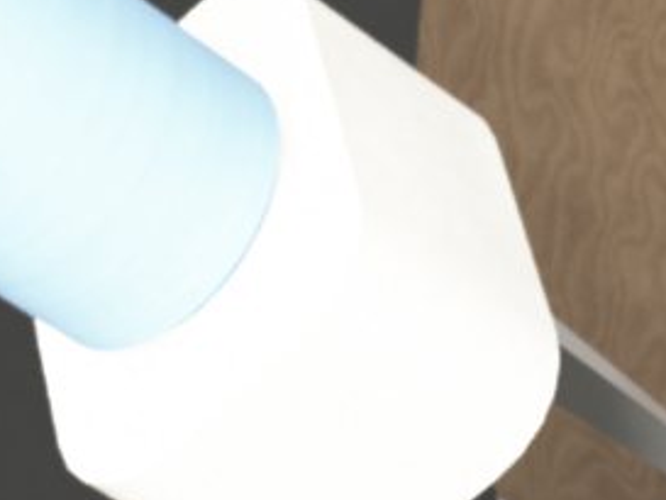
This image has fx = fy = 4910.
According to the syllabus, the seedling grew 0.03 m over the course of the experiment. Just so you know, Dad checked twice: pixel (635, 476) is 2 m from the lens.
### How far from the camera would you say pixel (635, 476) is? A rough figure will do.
2 m

